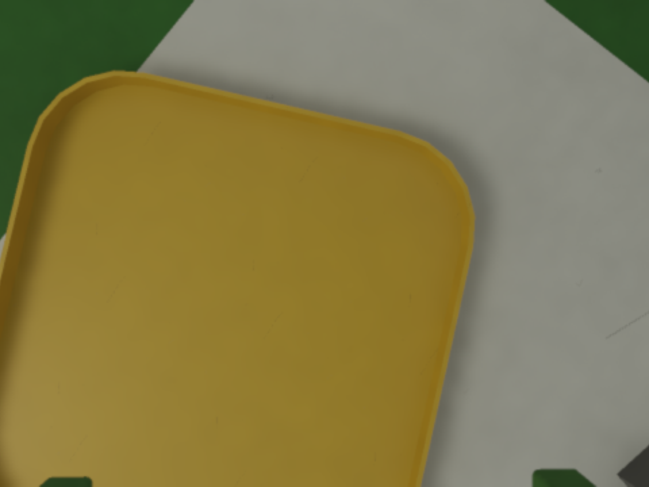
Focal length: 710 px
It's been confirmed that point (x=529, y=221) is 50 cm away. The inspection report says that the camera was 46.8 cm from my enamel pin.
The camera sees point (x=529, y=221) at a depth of 50 cm.
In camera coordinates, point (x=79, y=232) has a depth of 48.7 cm.
